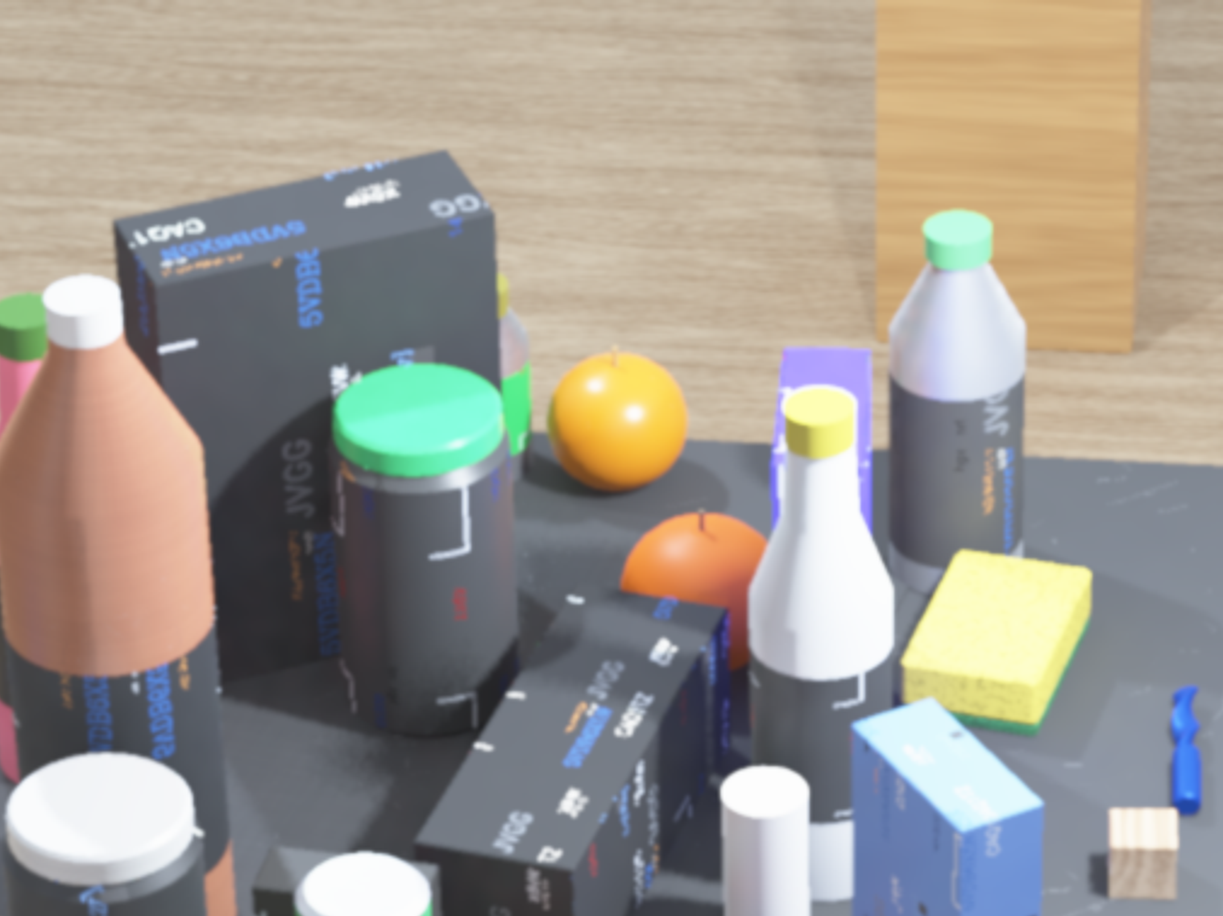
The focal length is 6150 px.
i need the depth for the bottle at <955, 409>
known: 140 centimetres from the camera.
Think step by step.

Depth: about 140.0 cm, as given
No estimate is needed, so the answer is 140.0 cm.
